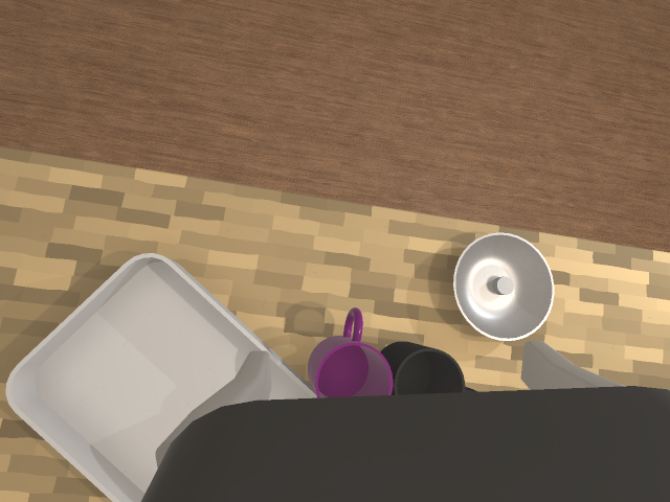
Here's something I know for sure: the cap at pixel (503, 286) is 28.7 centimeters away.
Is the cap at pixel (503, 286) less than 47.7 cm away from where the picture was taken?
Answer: yes
